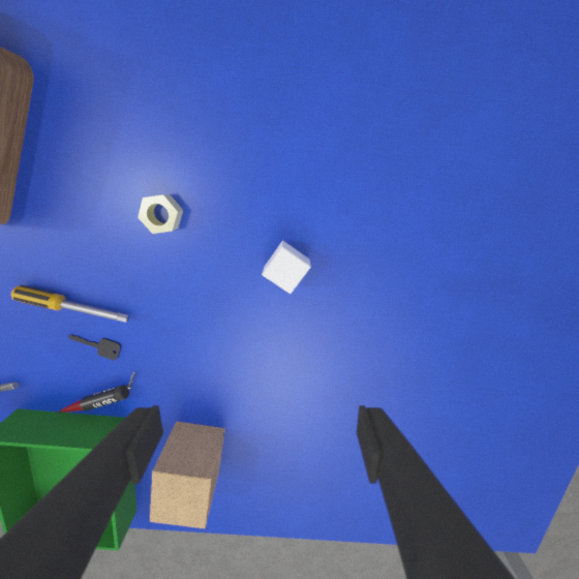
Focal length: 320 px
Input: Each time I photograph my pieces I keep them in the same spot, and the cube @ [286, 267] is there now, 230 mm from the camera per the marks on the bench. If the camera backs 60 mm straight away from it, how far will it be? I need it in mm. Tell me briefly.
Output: That would be 290 mm.
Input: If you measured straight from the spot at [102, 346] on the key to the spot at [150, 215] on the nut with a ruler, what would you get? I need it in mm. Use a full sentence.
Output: In the real scene, the spot at [102, 346] on the key and the spot at [150, 215] on the nut are separated by 126 mm, point to point.
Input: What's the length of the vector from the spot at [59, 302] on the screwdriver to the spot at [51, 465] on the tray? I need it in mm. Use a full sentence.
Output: The distance from the spot at [59, 302] on the screwdriver to the spot at [51, 465] on the tray is 186 mm.
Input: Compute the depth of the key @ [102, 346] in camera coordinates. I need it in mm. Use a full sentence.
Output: The z-distance from the camera to the key @ [102, 346] is 277 mm.
